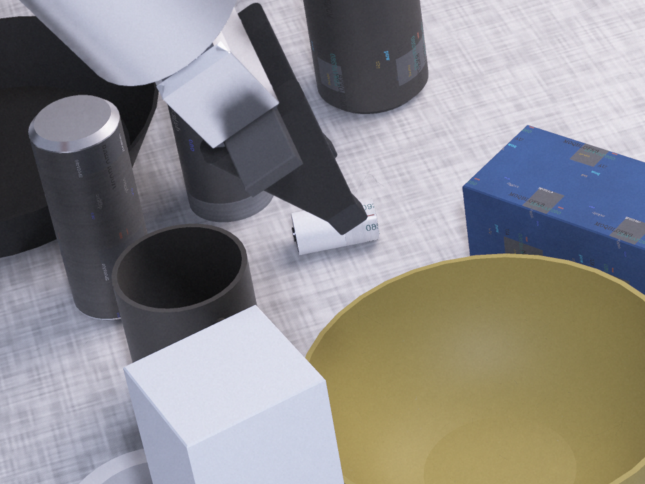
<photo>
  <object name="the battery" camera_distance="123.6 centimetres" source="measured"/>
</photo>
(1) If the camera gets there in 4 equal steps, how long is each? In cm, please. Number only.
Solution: 30.9
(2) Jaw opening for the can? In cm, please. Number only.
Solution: 5.2
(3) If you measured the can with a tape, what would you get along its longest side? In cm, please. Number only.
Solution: 13.9
